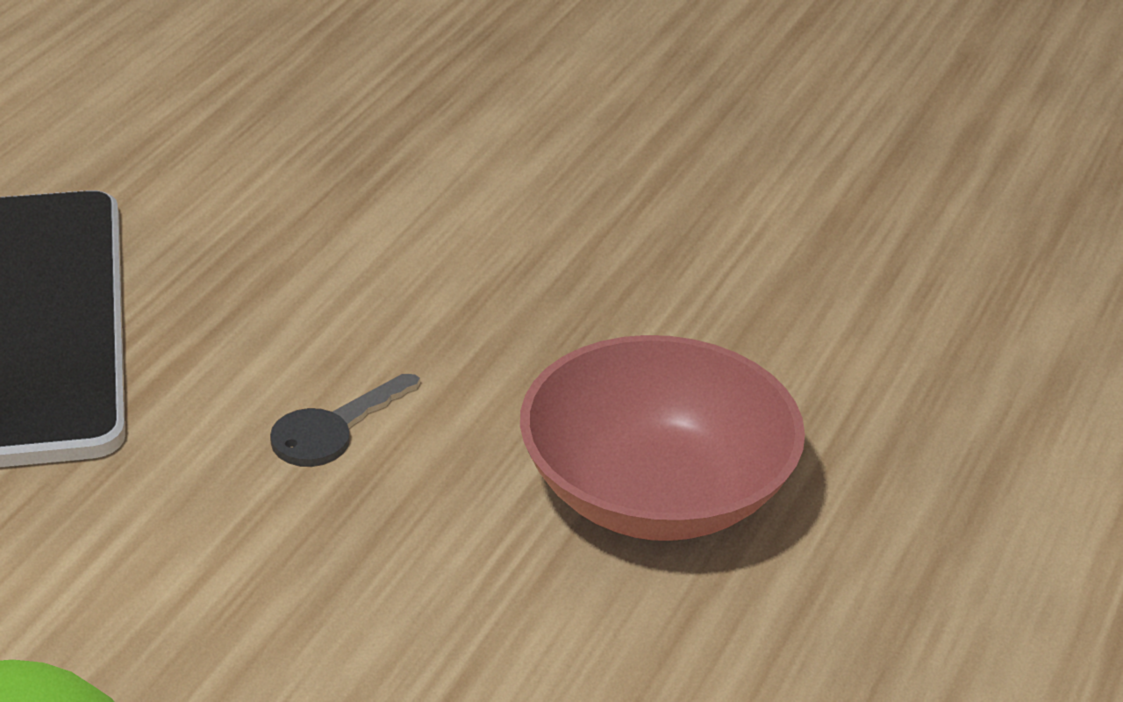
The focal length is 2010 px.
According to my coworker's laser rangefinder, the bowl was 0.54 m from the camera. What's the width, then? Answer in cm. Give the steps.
Distance from the camera = 54.0 cm, as given
Opposite edges: (523, 437), (804, 437)
Size in pixels = 804 - 523 = 281 px
Actual size = distance from the camera * size in pixels / focal length = 54.0 * 281 / 2010 = 7.5 cm
